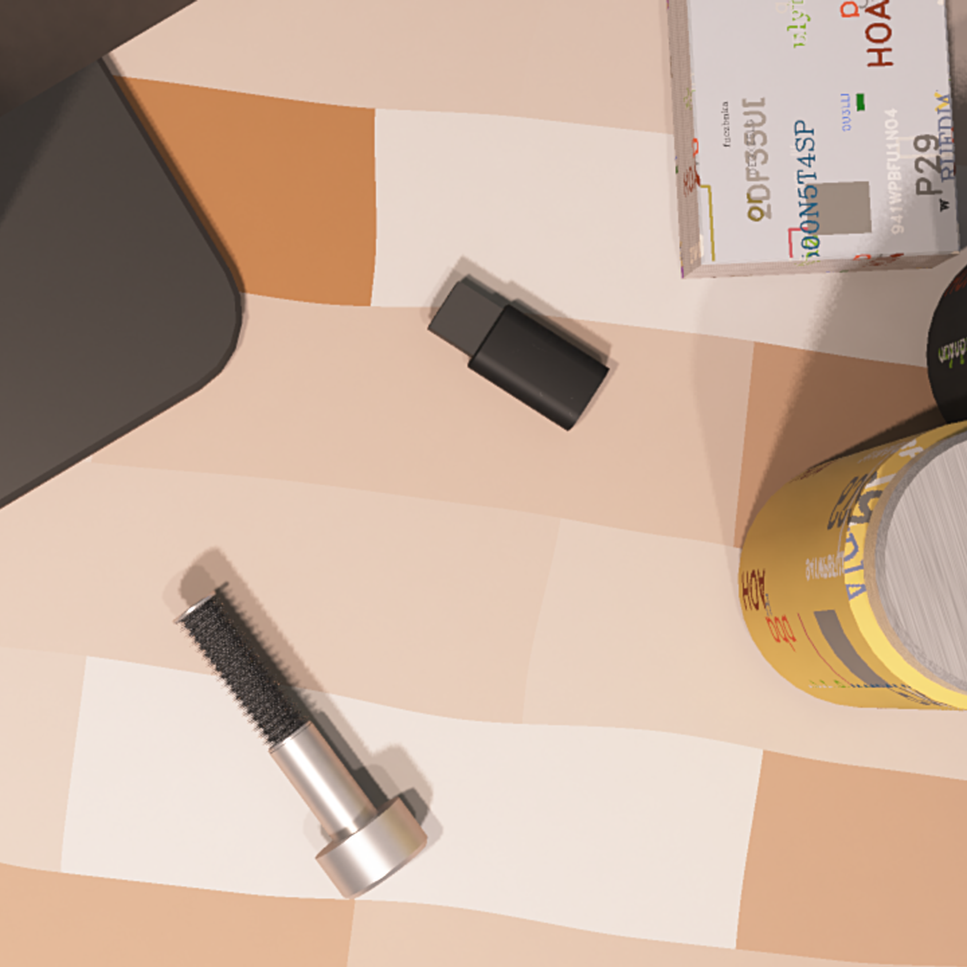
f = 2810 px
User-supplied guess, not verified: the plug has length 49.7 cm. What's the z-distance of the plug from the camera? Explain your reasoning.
Actual size ≈ 5.2 cm
Edge pixels: (442, 306), (590, 401)
Size in pixels = sqrt((590 - 442)^2 + (401 - 306)^2) = 176 px
Distance from the camera = focal length * actual size / size in pixels = 2810 * 5.2 / 176 = 83.0 cm
